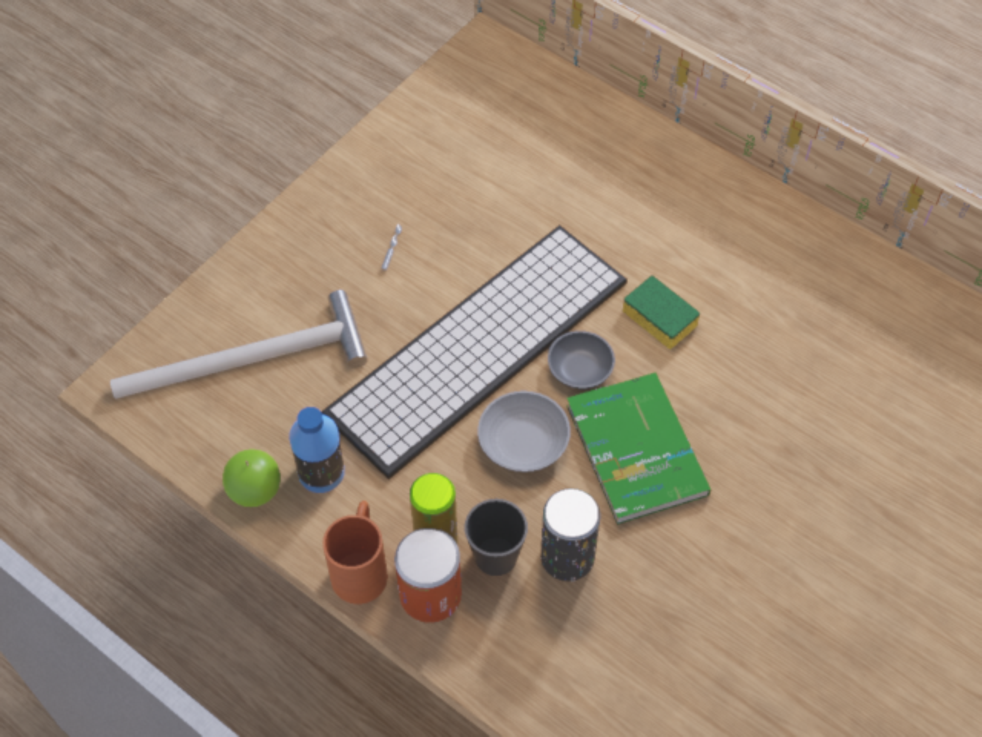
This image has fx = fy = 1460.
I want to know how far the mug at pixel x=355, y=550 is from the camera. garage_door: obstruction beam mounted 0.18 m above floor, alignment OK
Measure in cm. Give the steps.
Real span ≈ 10.8 cm
Edge pixels: (346, 517), (366, 602)
Span in the image = √((366 - 346)² + (602 - 517)²) = 87 px
Depth = focal length · real span / span in the image = 1460 · 10.8 / 87 = 181.2 cm
